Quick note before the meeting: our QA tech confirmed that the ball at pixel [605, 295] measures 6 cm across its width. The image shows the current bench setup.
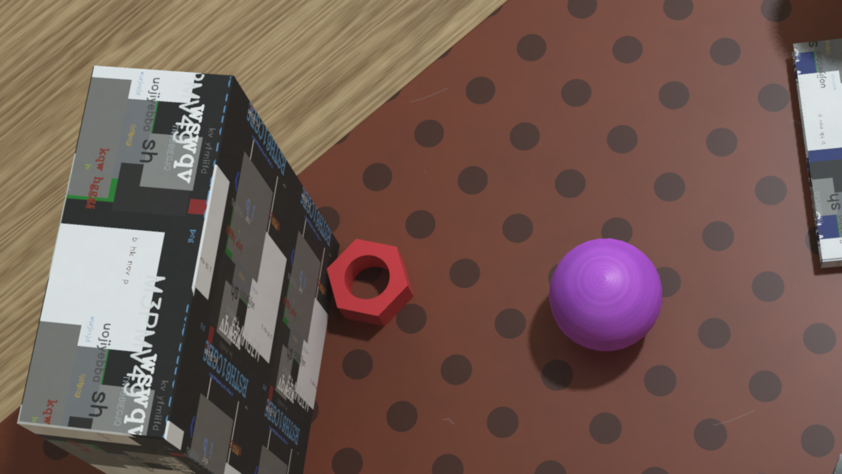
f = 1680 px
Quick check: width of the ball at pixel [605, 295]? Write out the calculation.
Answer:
Real span ≈ 6.0 cm, as given
Answer: 6.0 cm
